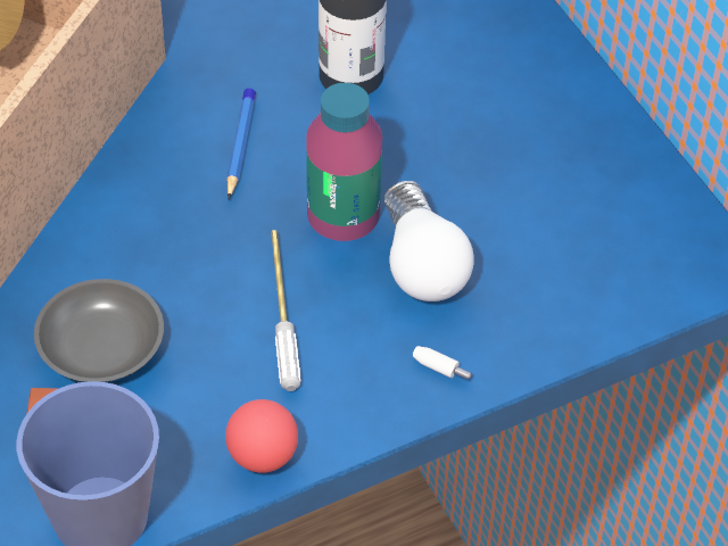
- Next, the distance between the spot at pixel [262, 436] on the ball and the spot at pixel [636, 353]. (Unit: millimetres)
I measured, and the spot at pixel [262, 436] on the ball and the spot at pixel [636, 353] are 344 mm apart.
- 344 mm
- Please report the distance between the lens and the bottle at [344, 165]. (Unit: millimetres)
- 1674 mm
